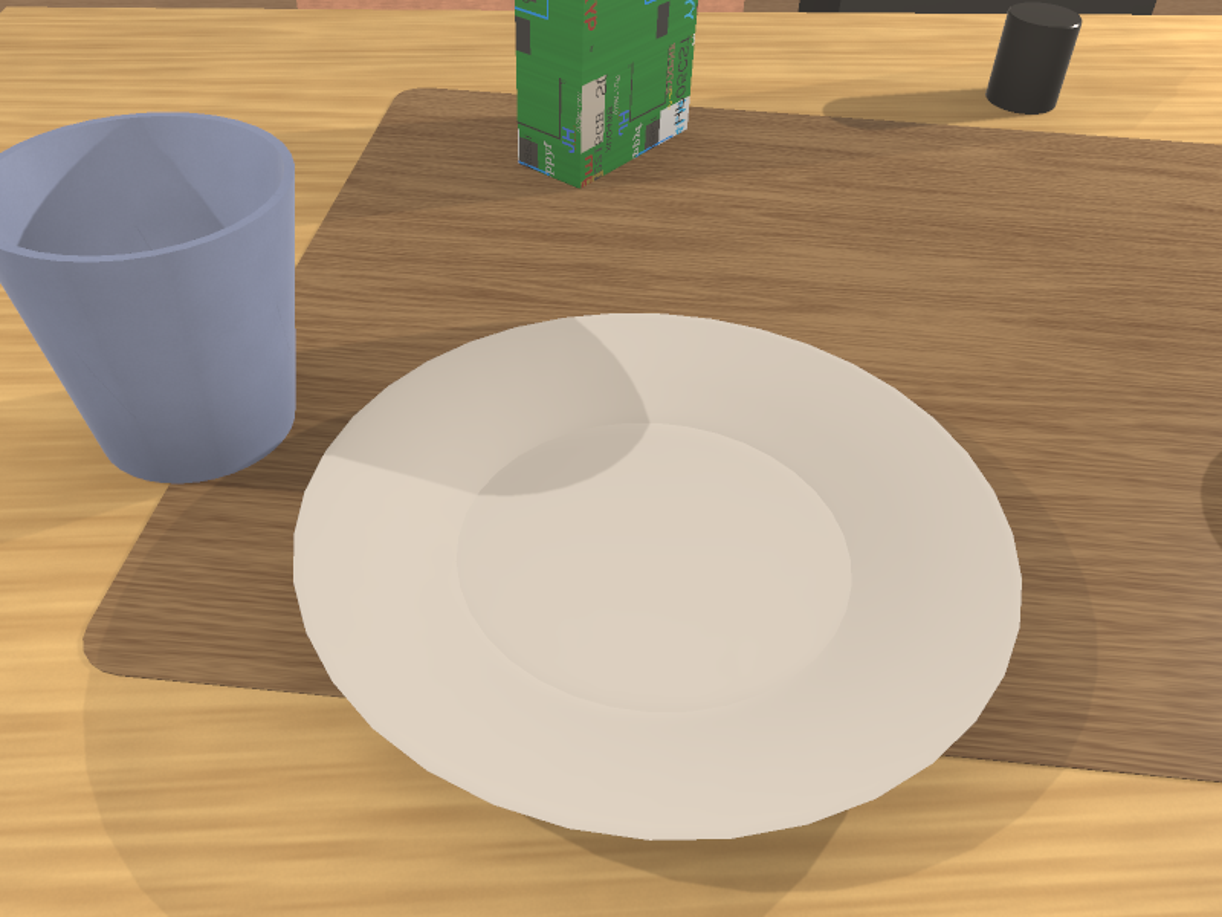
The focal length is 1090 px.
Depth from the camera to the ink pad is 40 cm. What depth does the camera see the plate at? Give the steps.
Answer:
Real size ≈ 20.0 cm
Edge pixels: (294, 576), (1021, 576)
Apparent size = 1021 - 294 = 727 px
Distance = focal length · real size / apparent size = 1090 · 20.0 / 727 = 30.0 cm
